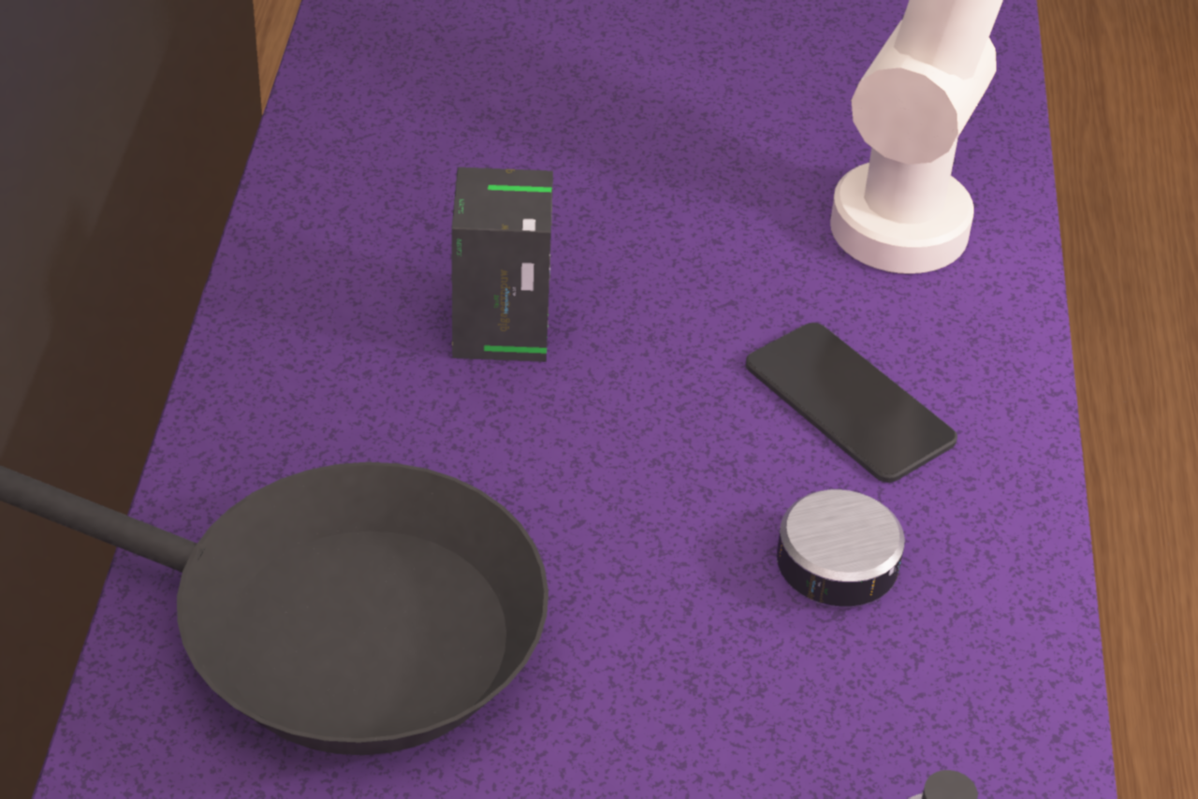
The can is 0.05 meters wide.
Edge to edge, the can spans 0.05 meters.
